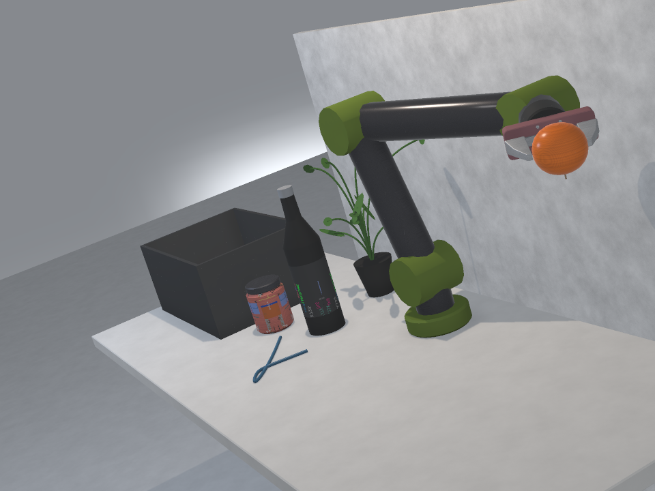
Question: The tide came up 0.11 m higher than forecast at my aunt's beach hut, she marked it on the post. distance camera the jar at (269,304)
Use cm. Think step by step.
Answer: Actual size ~ 12.1 cm
Edge pixels: (260, 277), (278, 332)
Apparent size = sqrt((278 - 260)**2 + (332 - 277)**2) = 58 px
Focal length ~ 1050 px
Distance = focal length * actual size / apparent size = 1050 * 12.1 / 58 = 219.1 cm
